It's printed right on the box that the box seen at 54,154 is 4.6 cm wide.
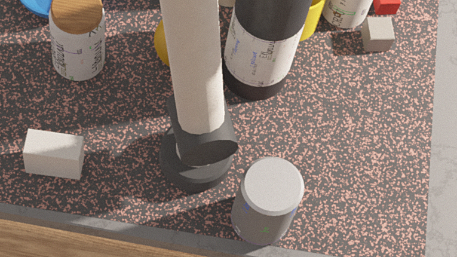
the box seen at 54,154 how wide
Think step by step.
Physical span ~ 4.6 cm (as stated)
So the width is 4.6 cm.
